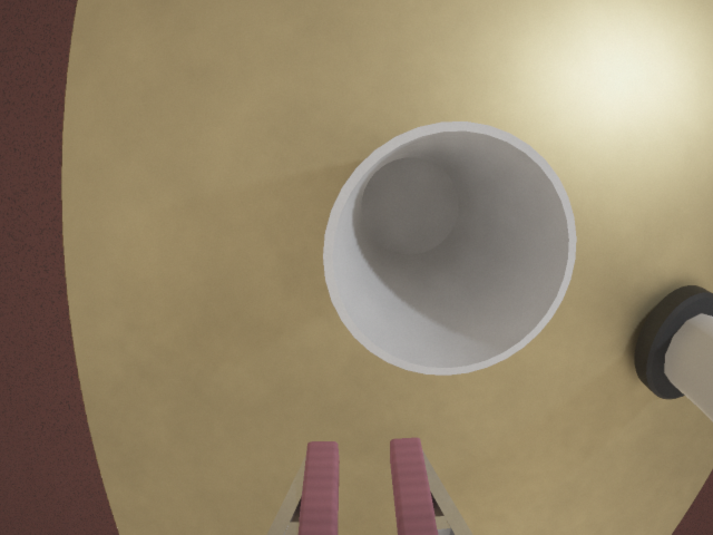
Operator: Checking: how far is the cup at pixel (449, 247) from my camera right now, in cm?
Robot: 23.8 centimetres
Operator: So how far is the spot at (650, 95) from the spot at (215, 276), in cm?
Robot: 30.1 centimetres
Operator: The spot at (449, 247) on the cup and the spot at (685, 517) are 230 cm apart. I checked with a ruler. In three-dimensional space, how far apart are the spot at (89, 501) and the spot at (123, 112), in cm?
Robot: 169.3 centimetres
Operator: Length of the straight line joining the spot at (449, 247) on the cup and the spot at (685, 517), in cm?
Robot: 230 centimetres
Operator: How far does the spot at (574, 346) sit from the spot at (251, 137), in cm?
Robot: 24.6 centimetres
